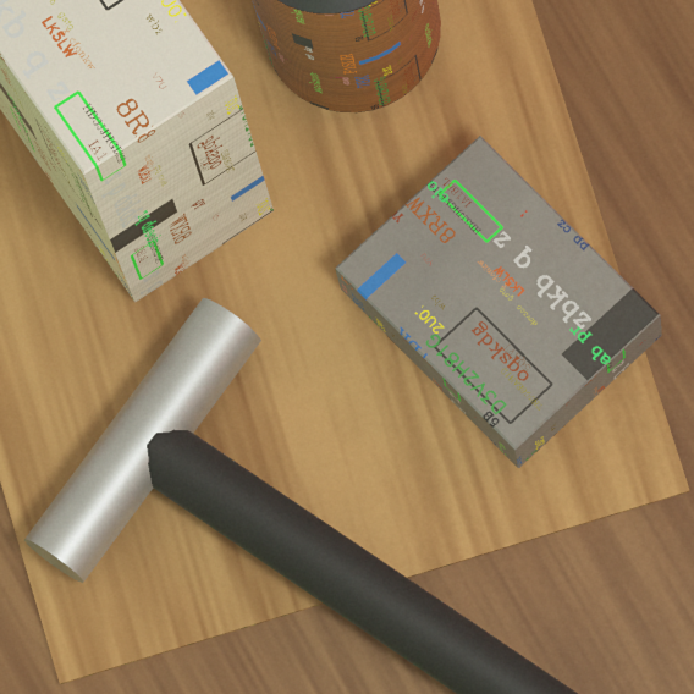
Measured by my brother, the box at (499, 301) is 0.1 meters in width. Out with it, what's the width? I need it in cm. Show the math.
Real size = 10.0 cm (given)
So the width is 10.0 cm.
